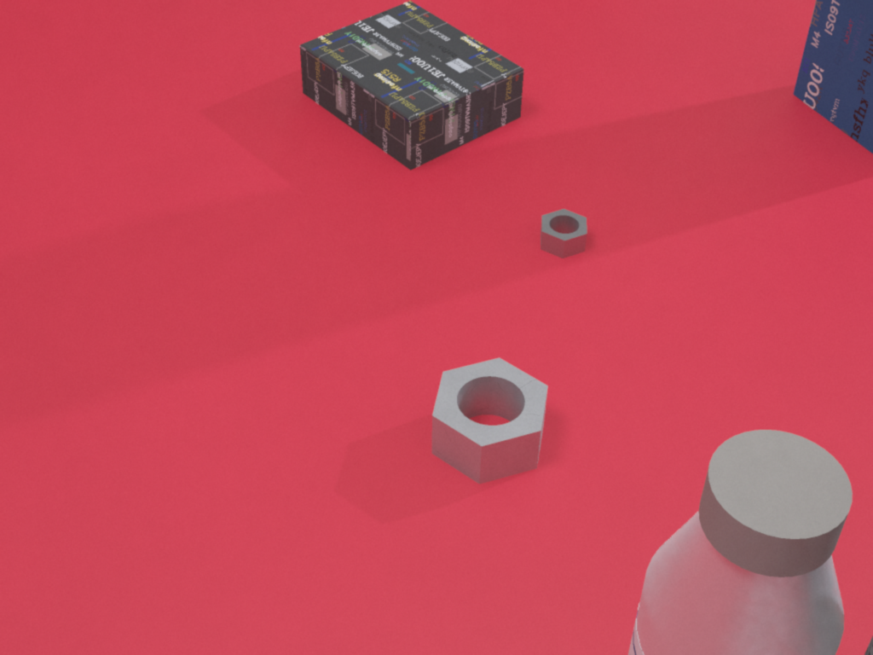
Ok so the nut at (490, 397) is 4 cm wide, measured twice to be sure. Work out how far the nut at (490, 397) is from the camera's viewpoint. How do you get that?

Physical span ≈ 4.0 cm (as stated)
Opposite edges: (433, 412), (542, 429)
Span in pixels = √((542 - 433)² + (429 - 412)²) = 110 px
Focal length ≈ 1250 px
Depth = focal length · physical span / span in pixels = 1250 · 4.0 / 110 = 45.5 cm
